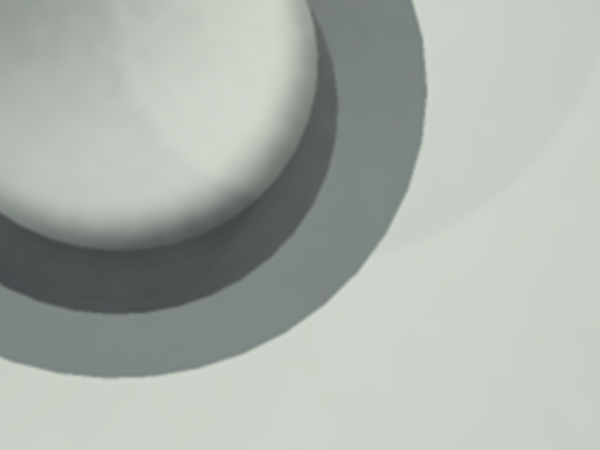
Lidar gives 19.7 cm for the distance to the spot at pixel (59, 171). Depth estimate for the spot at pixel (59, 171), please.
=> 19.7 cm
